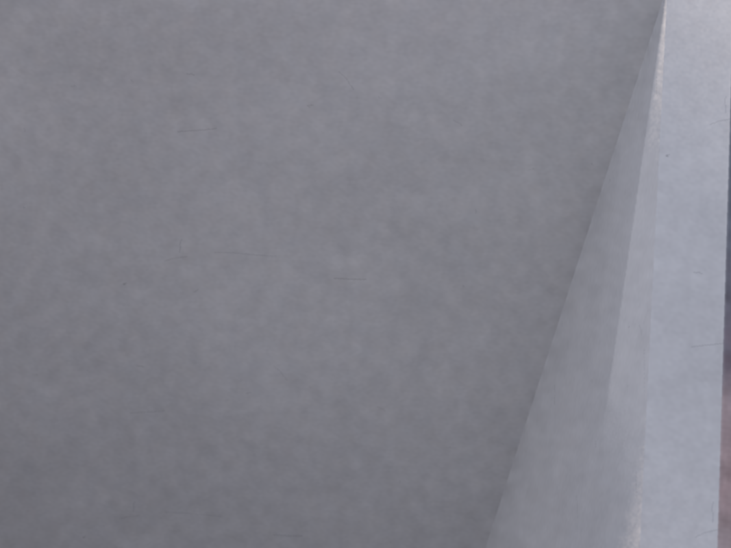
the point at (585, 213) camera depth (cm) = 44
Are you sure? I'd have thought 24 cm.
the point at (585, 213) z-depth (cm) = 44
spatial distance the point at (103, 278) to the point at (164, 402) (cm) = 3
